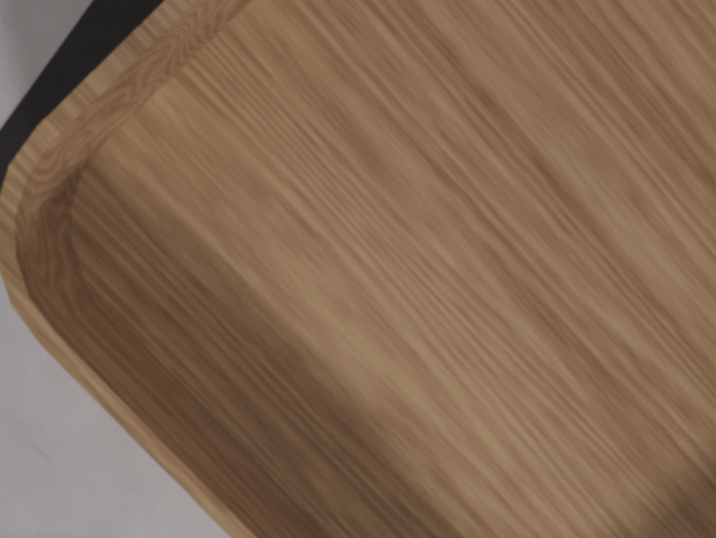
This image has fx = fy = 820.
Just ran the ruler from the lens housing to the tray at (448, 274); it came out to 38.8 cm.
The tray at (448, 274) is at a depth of 38.8 cm.
